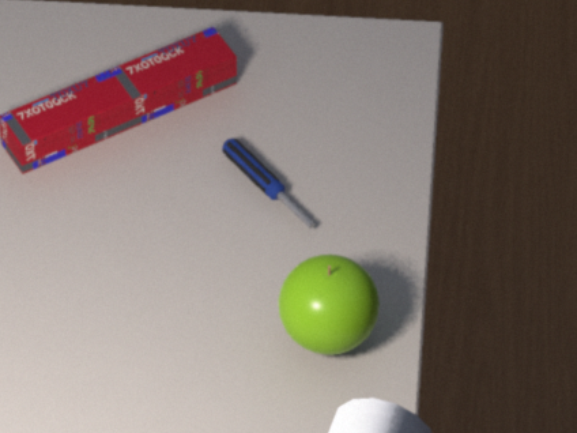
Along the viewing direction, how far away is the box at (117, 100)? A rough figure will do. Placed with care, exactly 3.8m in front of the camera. It's 3.8m, as stated.
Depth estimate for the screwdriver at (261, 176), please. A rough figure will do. The depth is 3.8m.
